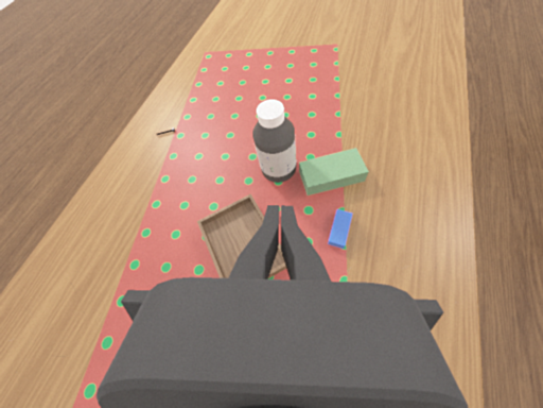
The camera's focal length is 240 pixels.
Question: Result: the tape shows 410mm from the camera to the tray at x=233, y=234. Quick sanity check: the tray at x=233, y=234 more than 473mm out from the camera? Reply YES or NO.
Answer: NO

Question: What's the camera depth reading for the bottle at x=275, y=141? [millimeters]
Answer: 362

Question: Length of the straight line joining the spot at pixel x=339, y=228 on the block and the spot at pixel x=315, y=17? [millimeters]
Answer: 660

